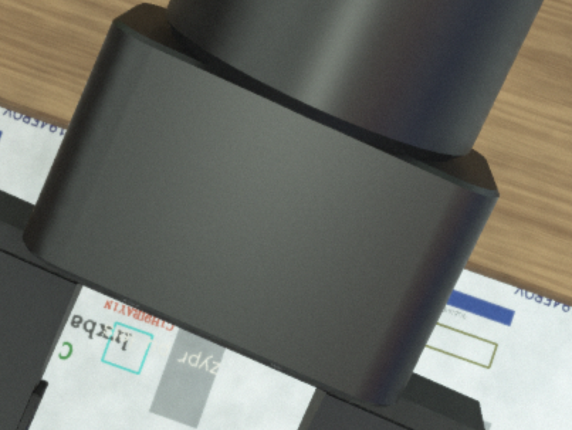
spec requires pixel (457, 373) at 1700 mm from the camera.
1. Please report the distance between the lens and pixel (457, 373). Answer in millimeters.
1505 mm.
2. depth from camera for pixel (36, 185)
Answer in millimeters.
1540 mm.
